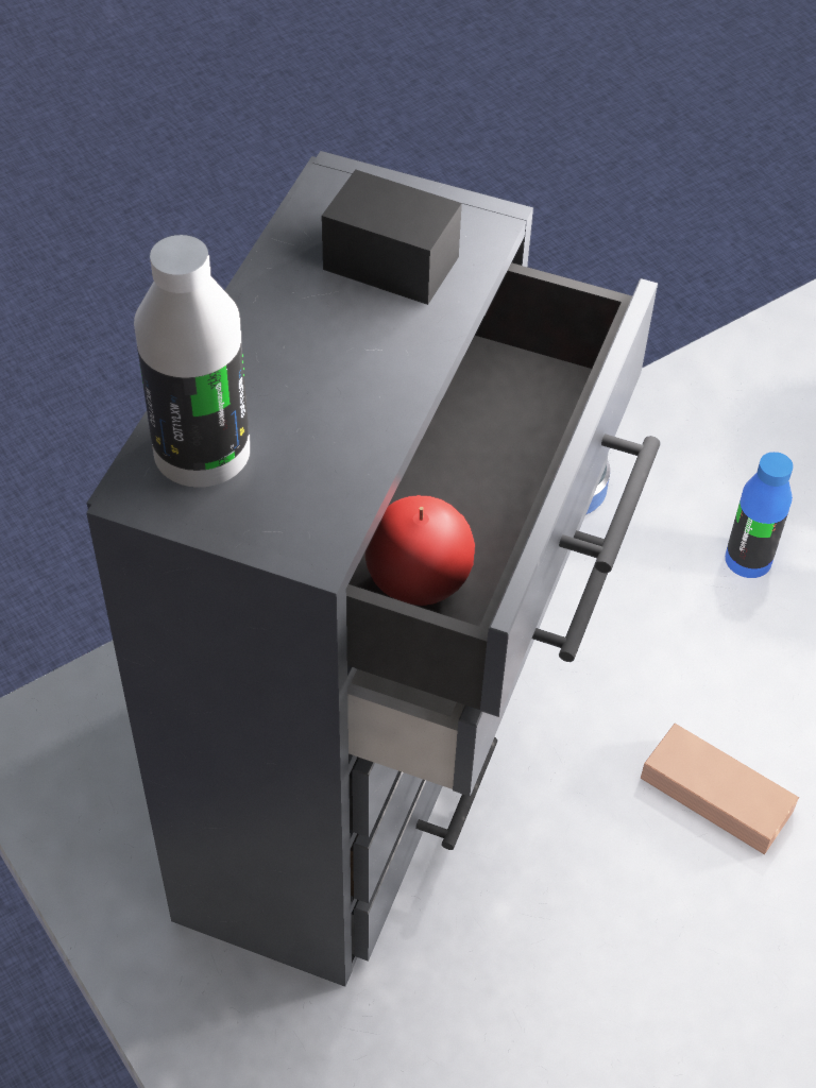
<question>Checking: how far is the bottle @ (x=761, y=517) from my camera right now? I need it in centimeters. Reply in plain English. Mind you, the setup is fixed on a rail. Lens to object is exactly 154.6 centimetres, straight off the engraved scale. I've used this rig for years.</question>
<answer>Relative to the camera, the bottle @ (x=761, y=517) sits at a depth of 154.6 cm.</answer>
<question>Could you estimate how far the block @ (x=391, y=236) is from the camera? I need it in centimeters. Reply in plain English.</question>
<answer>The camera sees the block @ (x=391, y=236) at a depth of 104.7 cm.</answer>
